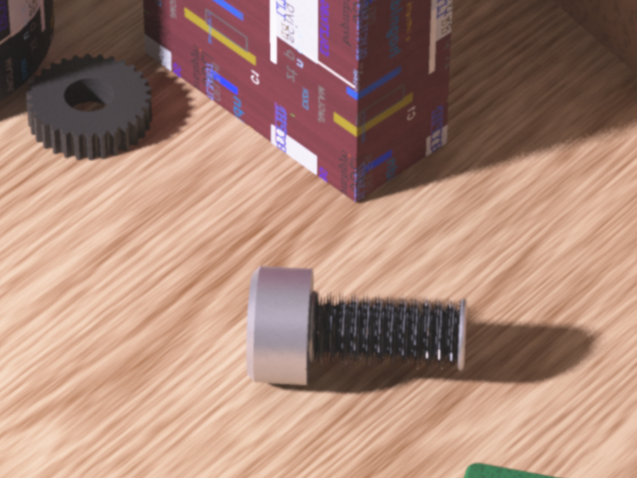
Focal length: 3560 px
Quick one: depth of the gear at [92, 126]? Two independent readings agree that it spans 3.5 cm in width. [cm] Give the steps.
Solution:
True size ≈ 3.5 cm (from the question)
Opposite edges: (27, 107), (151, 107)
Size in the image = 151 - 27 = 124 px
Distance = focal length * true size / size in the image = 3560 * 3.5 / 124 = 100.5 cm
